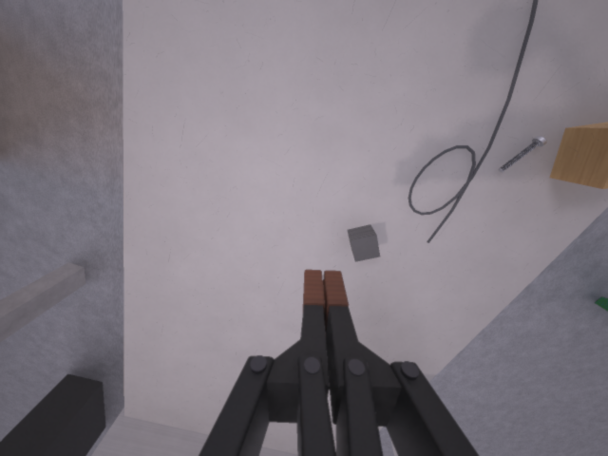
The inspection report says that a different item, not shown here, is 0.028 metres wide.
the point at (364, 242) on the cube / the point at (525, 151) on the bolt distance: 0.189 metres
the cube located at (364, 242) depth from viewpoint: 0.253 metres
